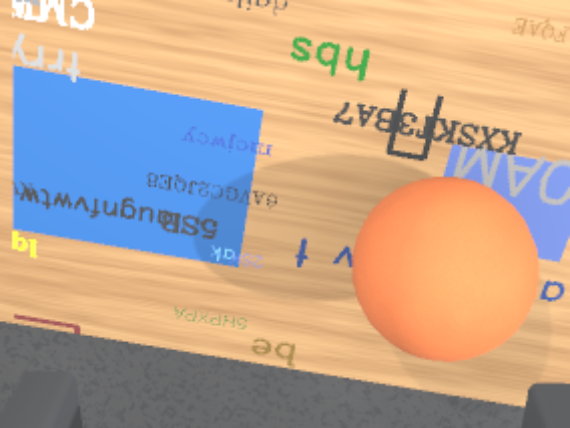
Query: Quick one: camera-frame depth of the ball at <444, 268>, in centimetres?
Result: 20.9
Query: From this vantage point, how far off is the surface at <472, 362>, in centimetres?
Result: 29
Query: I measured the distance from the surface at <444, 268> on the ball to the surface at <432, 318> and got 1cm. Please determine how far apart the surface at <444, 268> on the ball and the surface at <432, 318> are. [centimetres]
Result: 1
